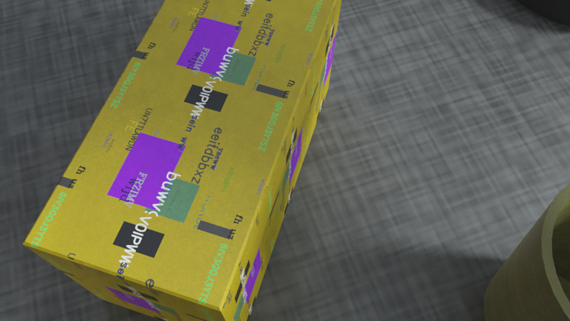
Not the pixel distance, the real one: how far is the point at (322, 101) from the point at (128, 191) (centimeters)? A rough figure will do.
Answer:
12 centimetres
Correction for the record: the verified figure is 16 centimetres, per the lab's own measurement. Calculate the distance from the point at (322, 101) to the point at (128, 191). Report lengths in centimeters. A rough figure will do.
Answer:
16 centimetres
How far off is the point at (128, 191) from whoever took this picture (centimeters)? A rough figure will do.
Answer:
20 centimetres
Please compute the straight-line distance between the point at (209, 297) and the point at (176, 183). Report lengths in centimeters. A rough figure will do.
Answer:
5 centimetres
